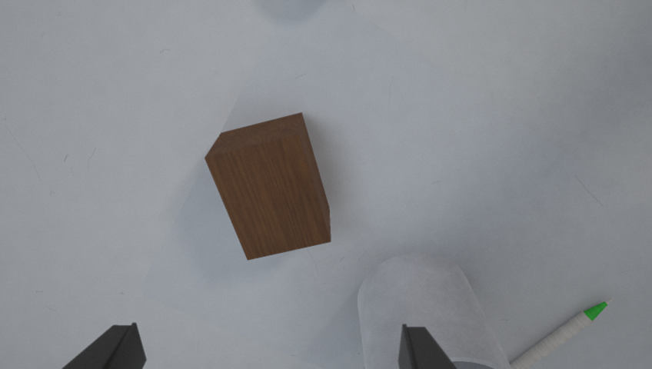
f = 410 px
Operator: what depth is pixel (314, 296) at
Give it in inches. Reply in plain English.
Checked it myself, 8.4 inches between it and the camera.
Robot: Depth: 8.4 inches.
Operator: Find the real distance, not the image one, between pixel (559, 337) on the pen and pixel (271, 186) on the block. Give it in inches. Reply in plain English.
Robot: Straight line: 7.2 inches.
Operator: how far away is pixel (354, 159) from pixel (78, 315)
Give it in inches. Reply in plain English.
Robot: I get 6.7 inches.
